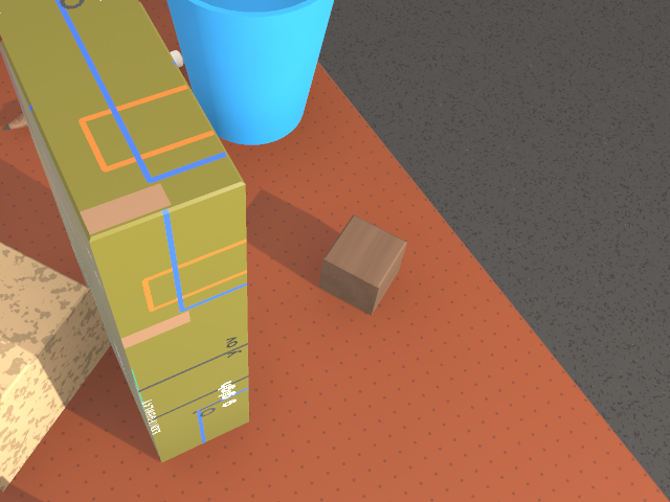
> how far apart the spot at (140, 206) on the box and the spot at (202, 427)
~16.3 centimetres
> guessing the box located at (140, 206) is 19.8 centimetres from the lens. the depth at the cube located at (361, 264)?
~37.8 centimetres
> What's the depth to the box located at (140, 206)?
~20.2 centimetres
